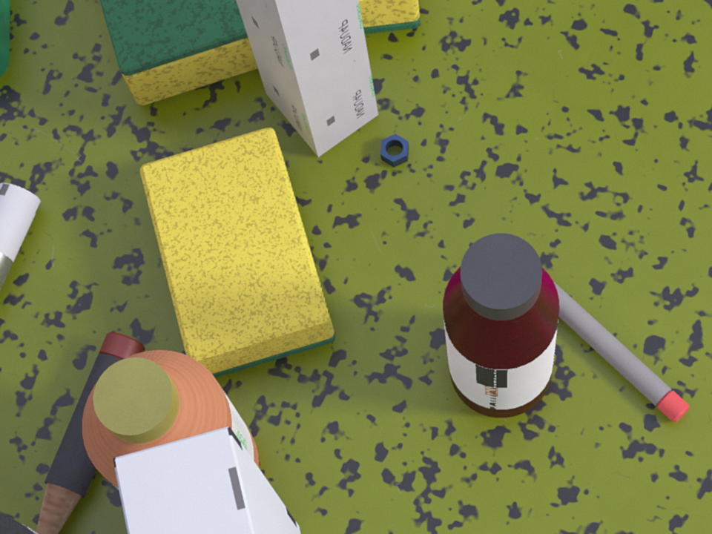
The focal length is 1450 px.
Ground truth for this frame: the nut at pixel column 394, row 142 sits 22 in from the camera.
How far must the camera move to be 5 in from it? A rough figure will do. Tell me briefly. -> That would be 17 in.
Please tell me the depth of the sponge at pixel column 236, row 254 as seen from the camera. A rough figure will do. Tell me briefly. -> Depth: 21 in.
